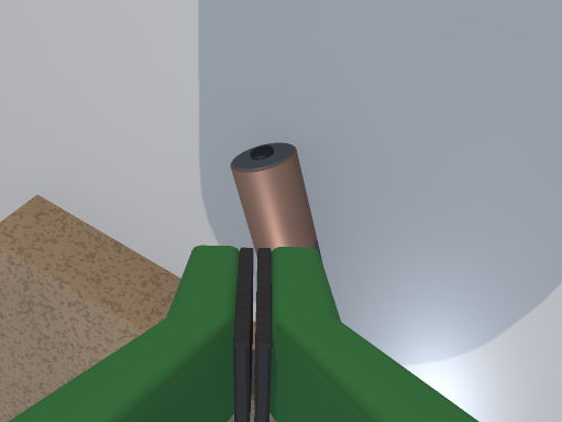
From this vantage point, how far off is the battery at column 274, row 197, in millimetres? 107 mm or so.
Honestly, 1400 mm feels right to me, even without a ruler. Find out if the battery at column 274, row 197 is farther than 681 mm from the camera no
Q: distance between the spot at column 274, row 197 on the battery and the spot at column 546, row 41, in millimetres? roughly 56 mm
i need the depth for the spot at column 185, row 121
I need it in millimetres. Depth: 119 mm.
